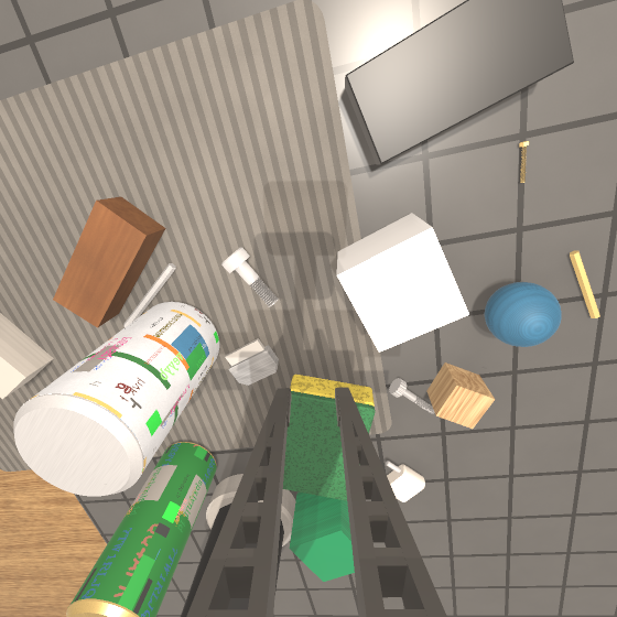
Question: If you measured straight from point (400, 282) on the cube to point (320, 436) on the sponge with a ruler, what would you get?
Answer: 14.8 cm

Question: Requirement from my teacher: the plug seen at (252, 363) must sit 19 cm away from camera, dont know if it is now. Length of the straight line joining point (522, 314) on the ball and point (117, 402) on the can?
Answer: 23 cm

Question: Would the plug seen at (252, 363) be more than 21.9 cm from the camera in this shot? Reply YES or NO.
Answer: YES

